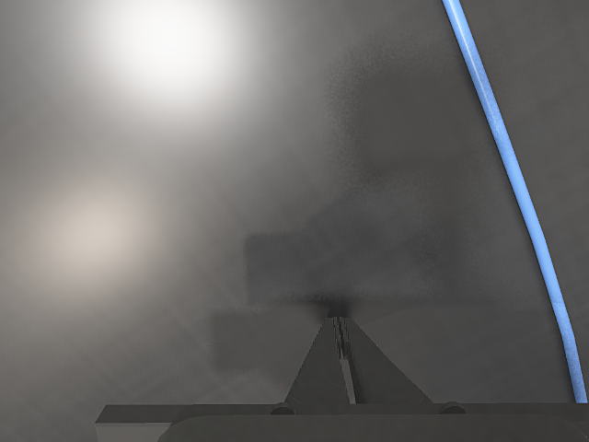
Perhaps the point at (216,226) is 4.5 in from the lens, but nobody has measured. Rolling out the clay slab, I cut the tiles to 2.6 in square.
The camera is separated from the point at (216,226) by 4.9 in.
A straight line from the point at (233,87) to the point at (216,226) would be 1.6 in long.
